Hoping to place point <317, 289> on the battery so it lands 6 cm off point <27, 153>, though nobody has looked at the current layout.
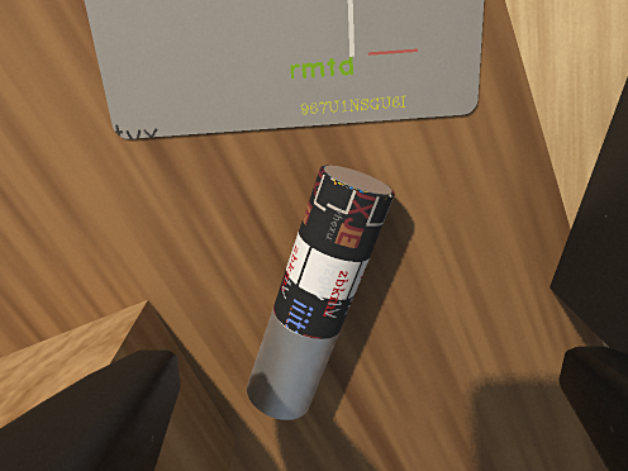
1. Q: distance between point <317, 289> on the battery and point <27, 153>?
About 8 cm.
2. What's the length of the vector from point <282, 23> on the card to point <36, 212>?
About 8 cm.
